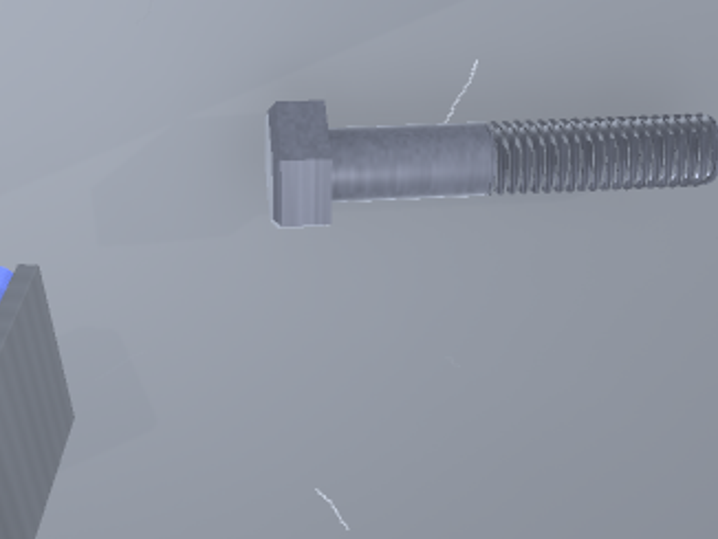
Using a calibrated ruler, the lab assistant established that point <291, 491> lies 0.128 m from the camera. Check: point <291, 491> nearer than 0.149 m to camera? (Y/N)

Y

